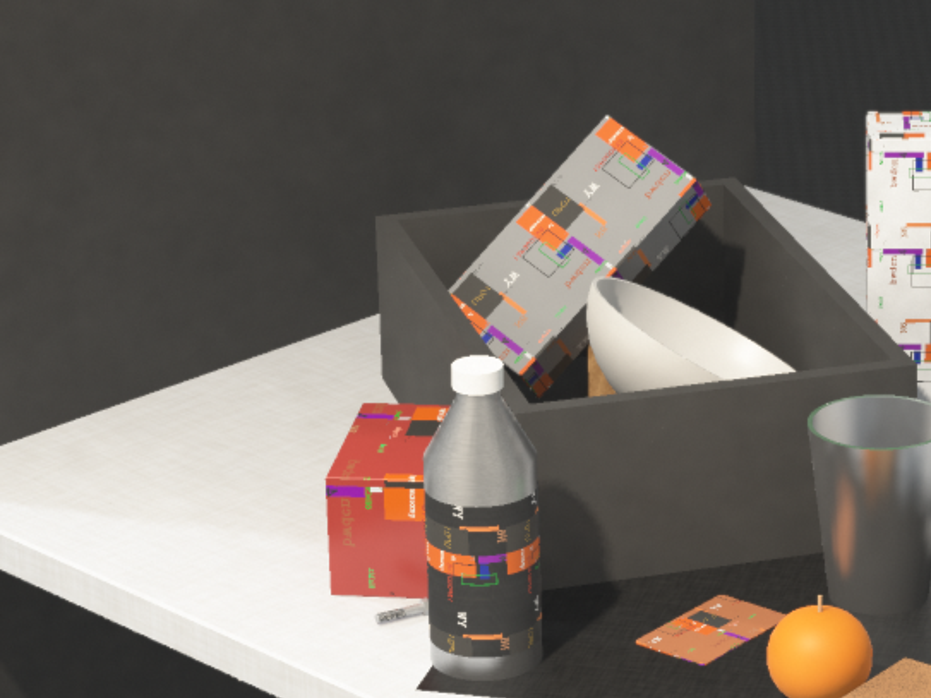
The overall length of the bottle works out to 0.19 m.
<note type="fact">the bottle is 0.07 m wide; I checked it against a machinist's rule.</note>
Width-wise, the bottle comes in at 0.07 m.
